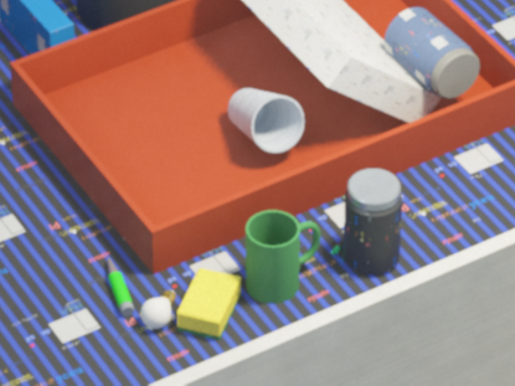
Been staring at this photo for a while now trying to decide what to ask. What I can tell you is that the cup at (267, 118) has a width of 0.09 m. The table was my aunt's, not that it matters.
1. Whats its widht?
0.09 m.
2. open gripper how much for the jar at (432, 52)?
About 0.07 m.
